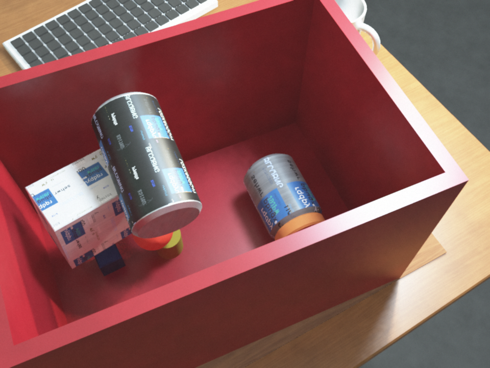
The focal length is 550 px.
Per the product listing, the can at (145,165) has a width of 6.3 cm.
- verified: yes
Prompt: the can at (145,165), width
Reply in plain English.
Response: That's given as 6.3 cm.

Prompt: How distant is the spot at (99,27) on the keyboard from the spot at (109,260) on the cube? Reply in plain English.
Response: 37.9 cm

